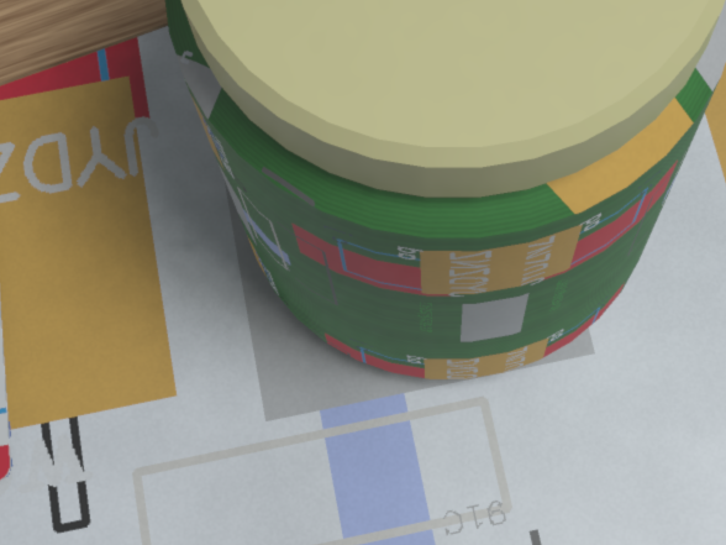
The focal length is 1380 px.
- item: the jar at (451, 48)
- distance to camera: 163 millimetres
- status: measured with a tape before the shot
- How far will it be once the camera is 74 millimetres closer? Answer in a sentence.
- Going by the figure you gave, it's 89 millimetres.
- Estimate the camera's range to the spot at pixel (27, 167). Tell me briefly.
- 272 millimetres.
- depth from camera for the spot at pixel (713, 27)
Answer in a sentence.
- The depth is 166 millimetres.
